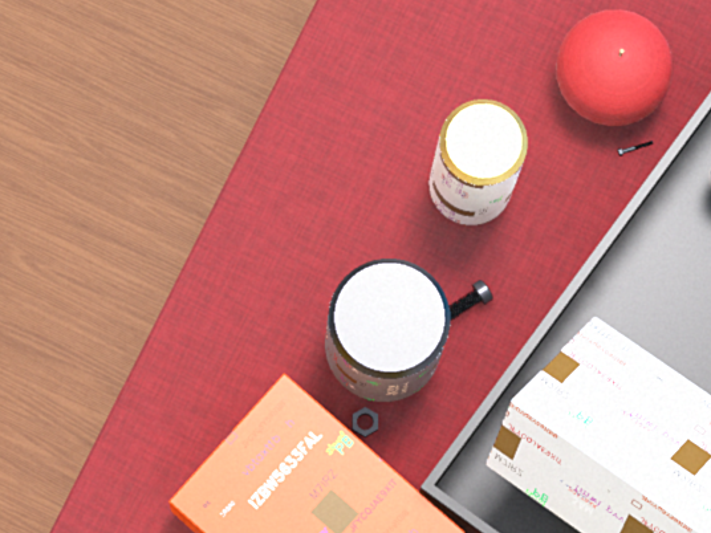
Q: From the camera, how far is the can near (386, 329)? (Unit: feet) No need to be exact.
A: 6 feet from the camera.
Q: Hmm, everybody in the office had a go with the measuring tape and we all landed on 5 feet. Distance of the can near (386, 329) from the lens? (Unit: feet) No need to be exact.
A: The stated value is 5 feet.
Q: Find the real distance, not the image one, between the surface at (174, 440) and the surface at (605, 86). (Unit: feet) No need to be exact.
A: Straight line: 1 foot.
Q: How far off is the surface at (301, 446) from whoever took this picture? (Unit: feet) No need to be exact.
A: 5 feet.
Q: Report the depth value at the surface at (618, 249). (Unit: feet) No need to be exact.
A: The depth is 5 feet.
